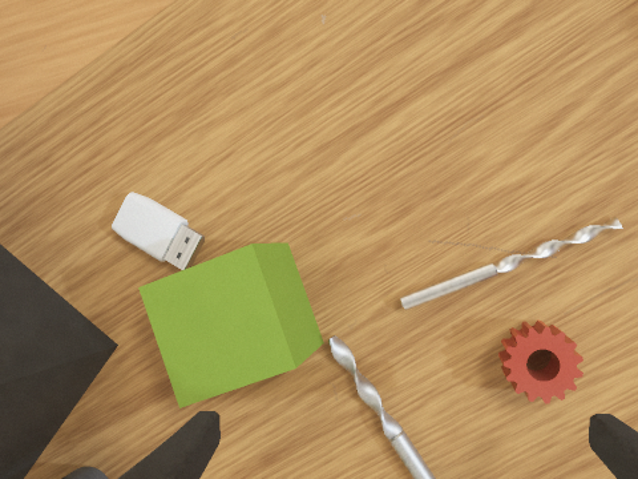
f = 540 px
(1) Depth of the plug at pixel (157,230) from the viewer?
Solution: about 19.4 centimeters
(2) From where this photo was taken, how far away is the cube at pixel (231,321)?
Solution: about 15.7 centimeters
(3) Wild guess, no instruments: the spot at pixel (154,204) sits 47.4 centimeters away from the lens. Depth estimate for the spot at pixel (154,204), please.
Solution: about 19.6 centimeters
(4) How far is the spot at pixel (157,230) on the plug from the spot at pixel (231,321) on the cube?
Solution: about 5.6 centimeters
